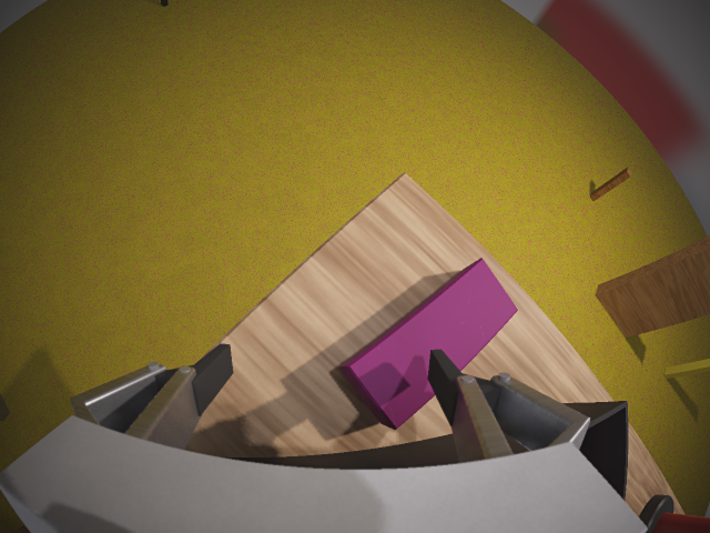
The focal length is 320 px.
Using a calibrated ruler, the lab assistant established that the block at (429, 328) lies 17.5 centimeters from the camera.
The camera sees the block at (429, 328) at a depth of 17.5 centimeters.
